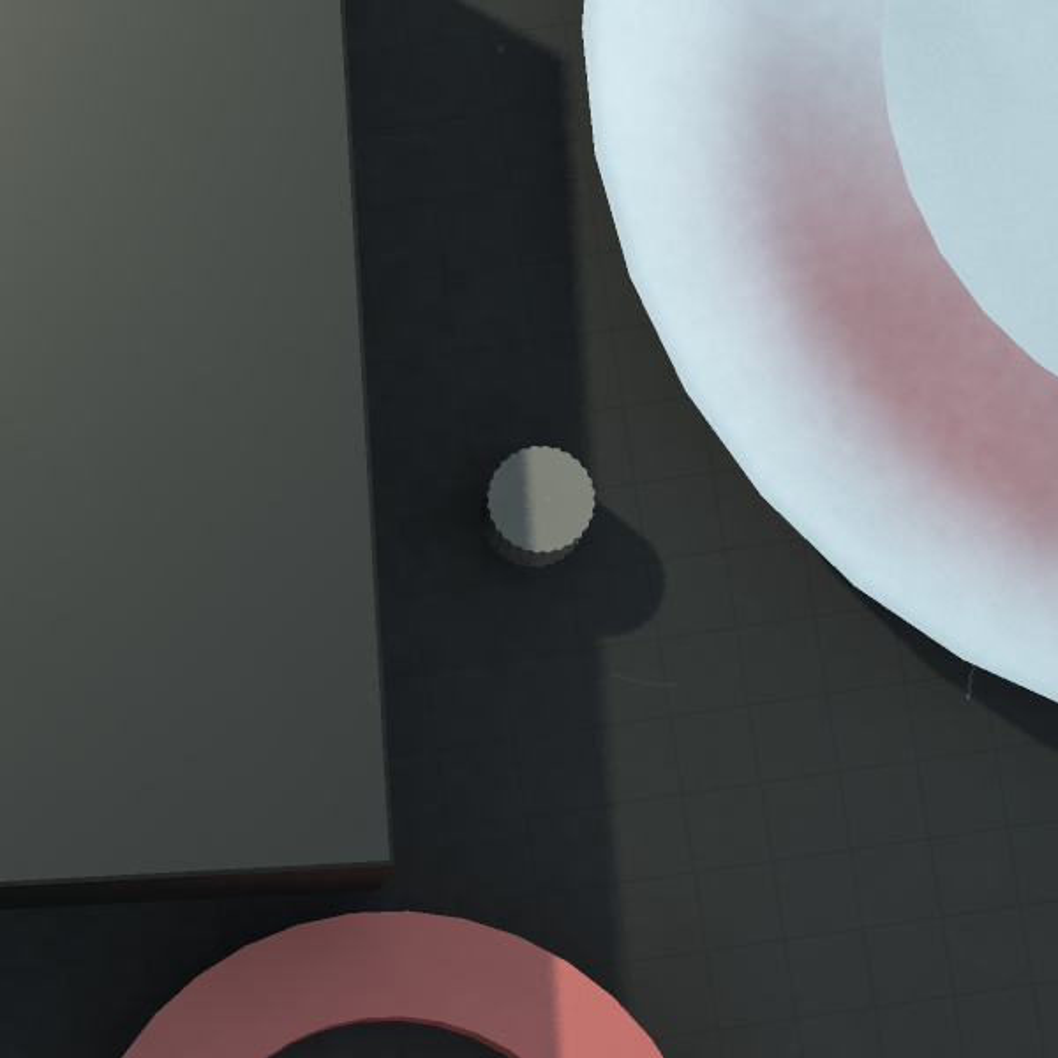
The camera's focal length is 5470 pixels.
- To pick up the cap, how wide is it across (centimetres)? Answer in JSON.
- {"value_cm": 1.8}
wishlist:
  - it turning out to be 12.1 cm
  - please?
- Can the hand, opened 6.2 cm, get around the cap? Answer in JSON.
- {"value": true}
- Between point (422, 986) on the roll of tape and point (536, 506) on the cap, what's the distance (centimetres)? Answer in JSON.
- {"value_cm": 8.7}
